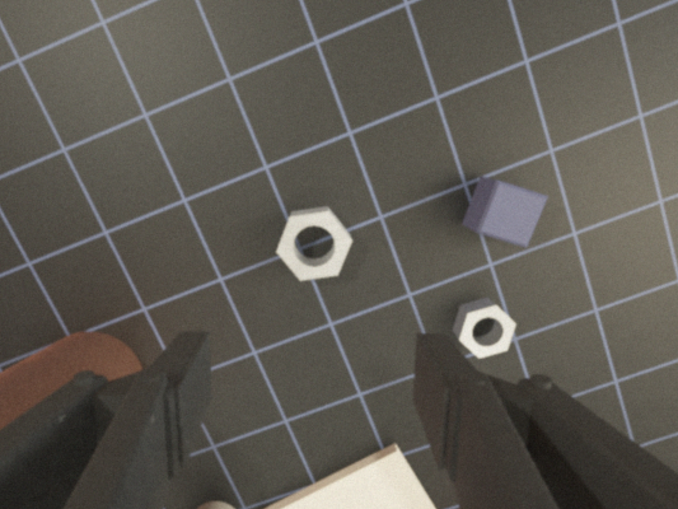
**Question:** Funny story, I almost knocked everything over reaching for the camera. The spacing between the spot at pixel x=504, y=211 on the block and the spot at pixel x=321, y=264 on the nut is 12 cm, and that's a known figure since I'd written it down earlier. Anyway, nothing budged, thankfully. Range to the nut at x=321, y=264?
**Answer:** Approx. 33.5 cm

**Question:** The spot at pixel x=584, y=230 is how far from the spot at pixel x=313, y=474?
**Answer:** Approx. 27 cm

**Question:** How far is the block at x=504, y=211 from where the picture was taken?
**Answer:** Approx. 31.6 cm

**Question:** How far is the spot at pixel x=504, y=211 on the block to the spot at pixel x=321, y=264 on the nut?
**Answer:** 12 cm

